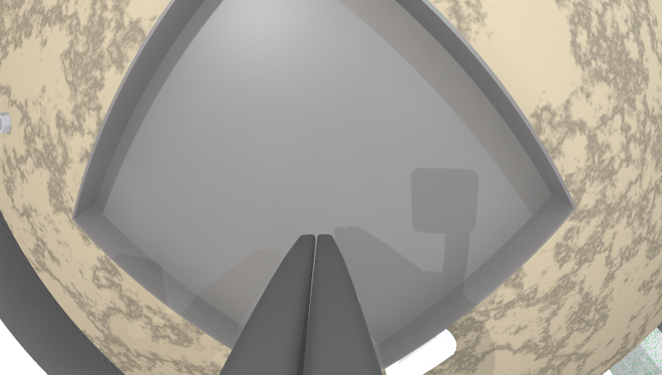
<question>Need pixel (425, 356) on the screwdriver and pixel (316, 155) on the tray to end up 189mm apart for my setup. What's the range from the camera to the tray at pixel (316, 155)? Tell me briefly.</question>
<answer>Estimated at 164mm.</answer>
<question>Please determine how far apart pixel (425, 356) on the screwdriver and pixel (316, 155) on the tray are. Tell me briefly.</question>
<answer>Around 177mm.</answer>
